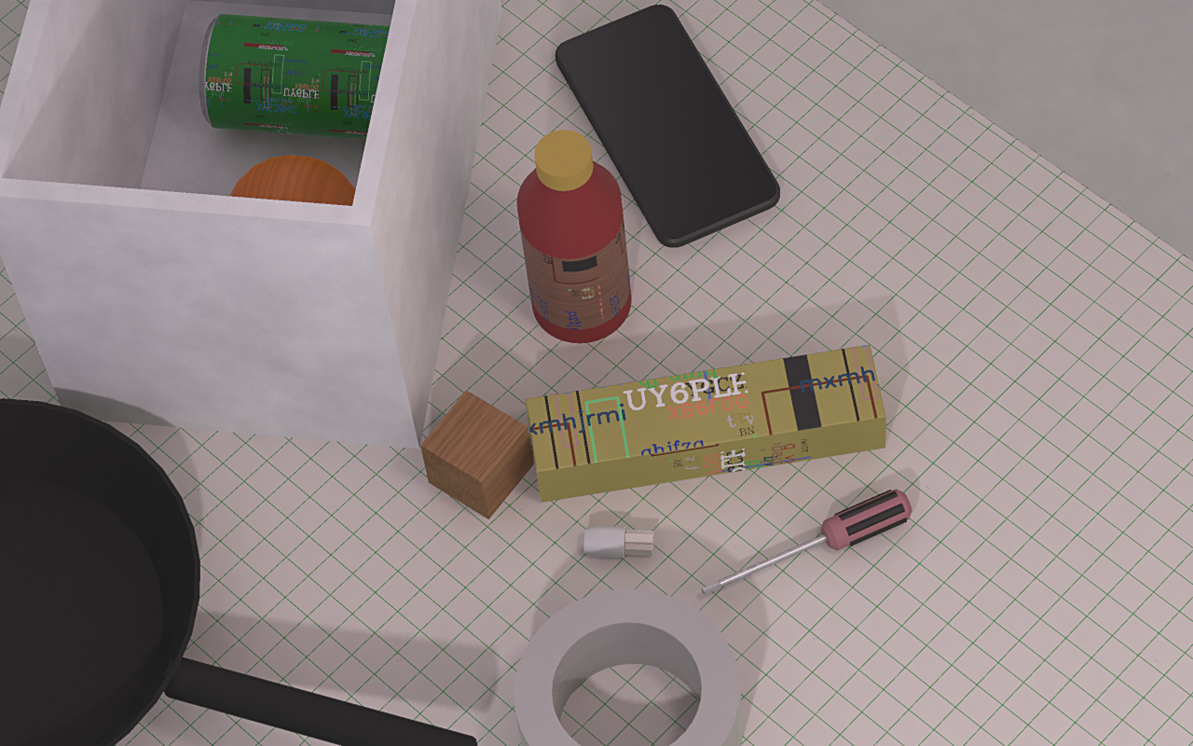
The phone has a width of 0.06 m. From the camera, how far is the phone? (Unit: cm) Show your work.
Real size ≈ 6.0 cm (as stated)
Opposite edges: (611, 157), (722, 93)
Size in pixels = √((722 − 611)² + (157 − 93)²) = 128 px
Focal length ≈ 3300 px
Depth = focal length × real size / size in pixels = 3300 × 6.0 / 128 = 154.7 cm
